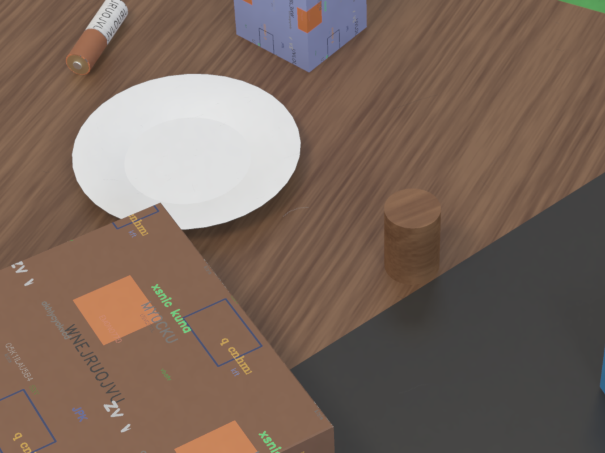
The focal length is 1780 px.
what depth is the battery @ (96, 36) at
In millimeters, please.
1222 mm.
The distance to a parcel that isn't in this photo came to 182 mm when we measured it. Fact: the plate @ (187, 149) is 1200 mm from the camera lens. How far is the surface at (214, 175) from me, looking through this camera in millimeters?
1181 mm.
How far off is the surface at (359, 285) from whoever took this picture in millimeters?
1113 mm.
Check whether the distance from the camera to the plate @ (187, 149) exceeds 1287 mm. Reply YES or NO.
NO.
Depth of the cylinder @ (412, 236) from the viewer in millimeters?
1080 mm.
